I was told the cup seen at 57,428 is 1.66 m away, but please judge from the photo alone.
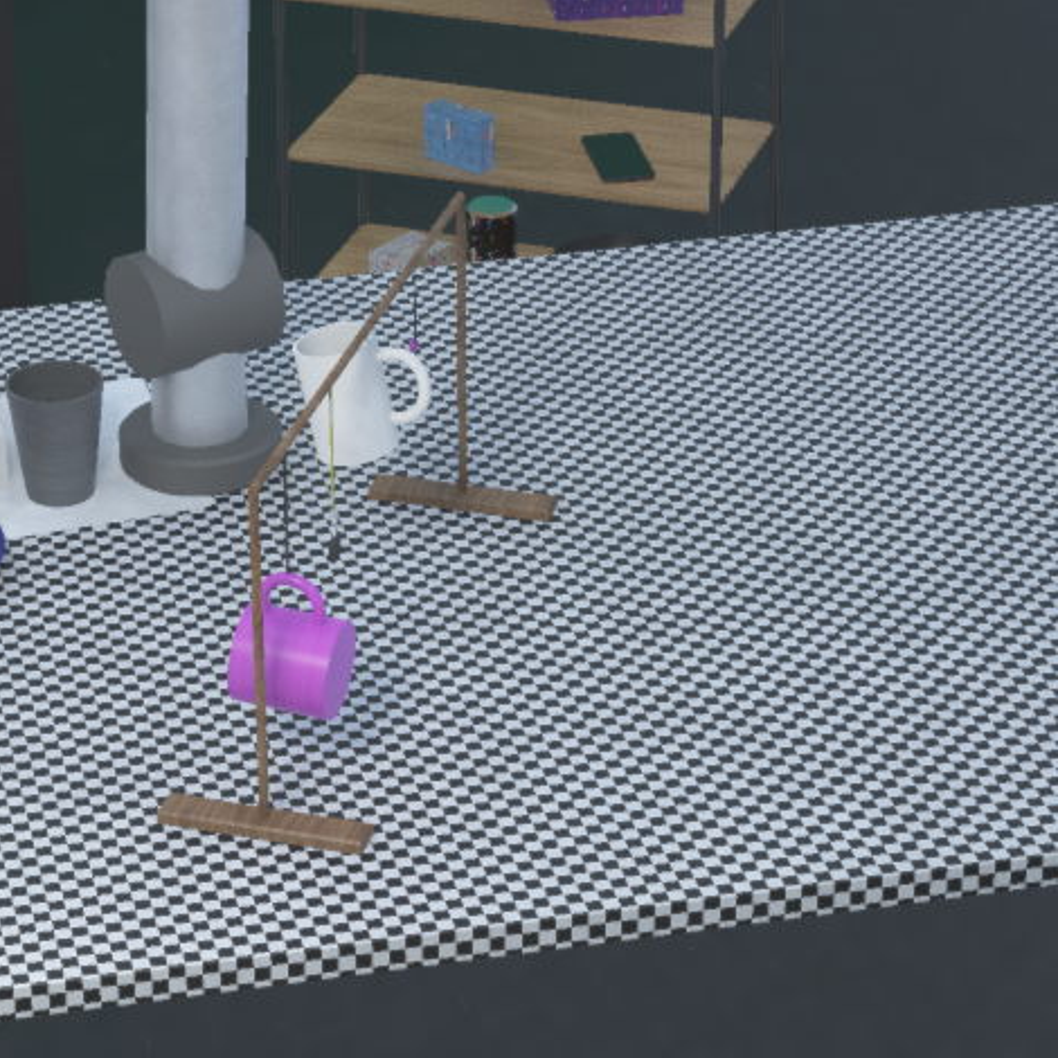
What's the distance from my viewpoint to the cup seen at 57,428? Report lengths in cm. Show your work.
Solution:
Real size: about 12.6 cm
Edge pixels: (54, 361), (54, 505)
Size in the image = 505 - 361 = 144 px
Focal length: about 4000 px
Depth = focal length * real size / size in the image = 4000 * 12.6 / 144 = 350.0 cm
